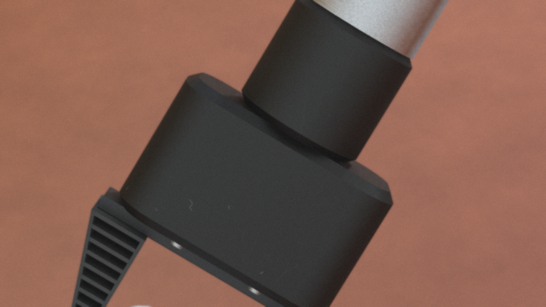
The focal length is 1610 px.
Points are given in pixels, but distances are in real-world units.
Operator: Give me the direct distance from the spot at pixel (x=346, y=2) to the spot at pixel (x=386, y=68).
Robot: The distance is about 2.9 cm.
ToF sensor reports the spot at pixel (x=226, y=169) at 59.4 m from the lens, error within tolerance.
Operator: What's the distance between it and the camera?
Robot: That 59.4 m doesn't fit this picture. I'd estimate 59.4 cm.
